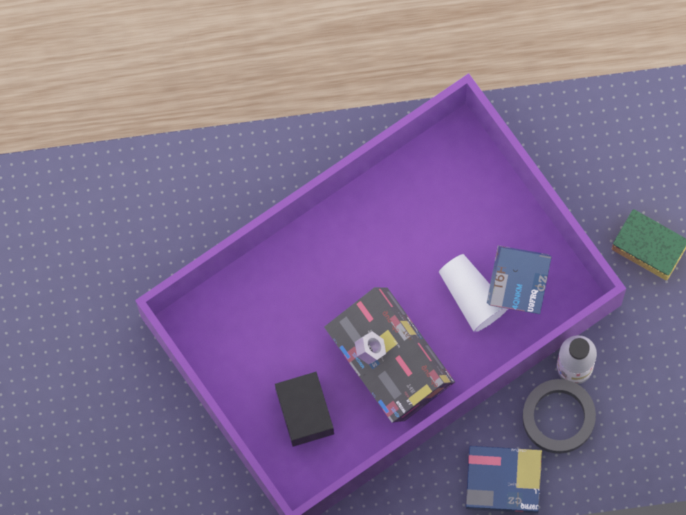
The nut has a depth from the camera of 5.4 m.
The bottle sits 5.3 m from the camera.
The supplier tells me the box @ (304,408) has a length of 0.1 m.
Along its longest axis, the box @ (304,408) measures 0.1 m.
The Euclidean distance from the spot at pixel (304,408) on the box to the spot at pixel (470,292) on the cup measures 0.3 m.
